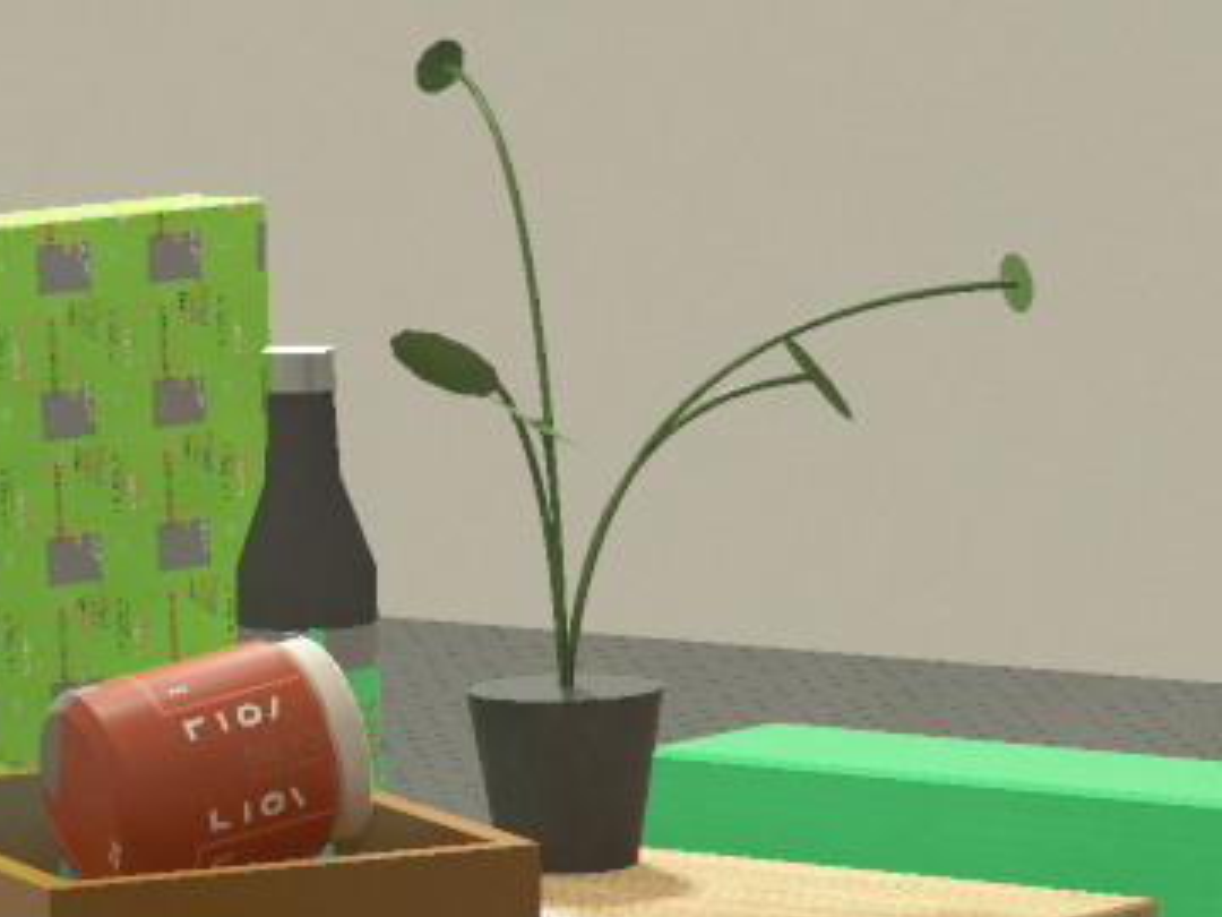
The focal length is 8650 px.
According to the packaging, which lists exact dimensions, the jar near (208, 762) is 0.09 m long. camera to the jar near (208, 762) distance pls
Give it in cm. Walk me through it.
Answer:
Actual span ≈ 9.0 cm (as stated)
Opposite edges: (50, 807), (360, 730)
Span in the image = √((360 - 50)² + (807 - 730)²) = 319 px
Depth = focal length · actual span / span in the image = 8650 · 9.0 / 319 = 244.0 cm
